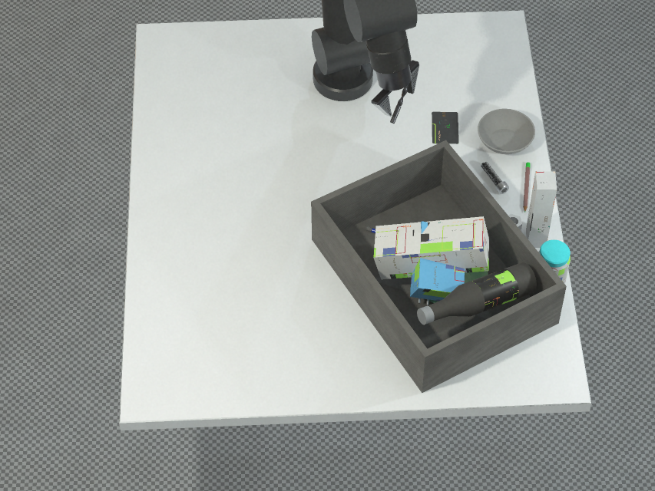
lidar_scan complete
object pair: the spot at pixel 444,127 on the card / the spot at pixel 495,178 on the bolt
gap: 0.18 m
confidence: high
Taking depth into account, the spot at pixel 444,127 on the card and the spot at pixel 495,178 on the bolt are 0.18 m apart.
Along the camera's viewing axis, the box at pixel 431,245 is 2.84 m out.
